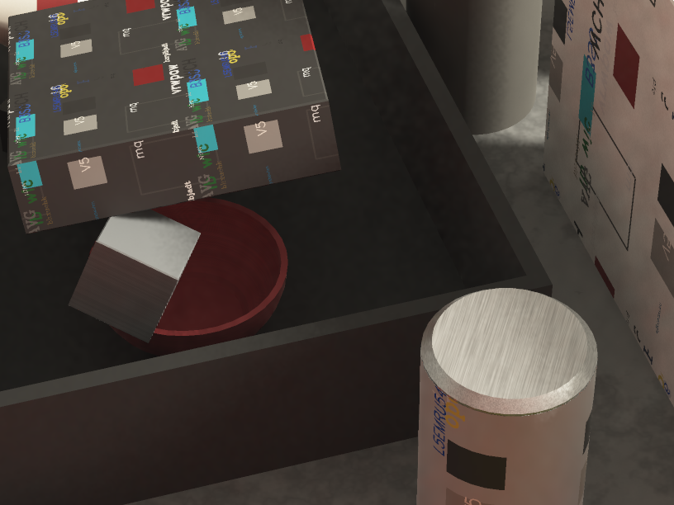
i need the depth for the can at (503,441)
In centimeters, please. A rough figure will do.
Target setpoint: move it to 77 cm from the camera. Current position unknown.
85 cm
